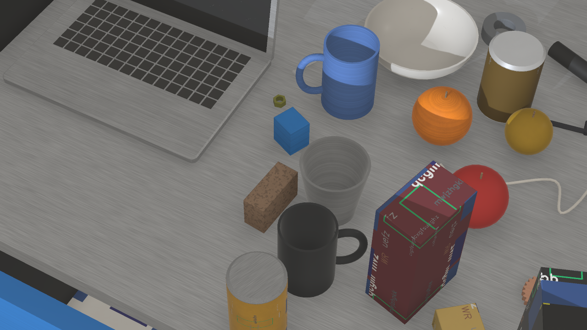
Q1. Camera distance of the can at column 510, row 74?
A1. Approximately 1.28 m.

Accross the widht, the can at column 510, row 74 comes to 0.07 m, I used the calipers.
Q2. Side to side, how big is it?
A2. 0.07 m.

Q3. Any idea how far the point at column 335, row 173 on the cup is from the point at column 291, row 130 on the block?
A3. Approximately 0.08 m.

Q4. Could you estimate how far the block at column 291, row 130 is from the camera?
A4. Approximately 1.24 m.

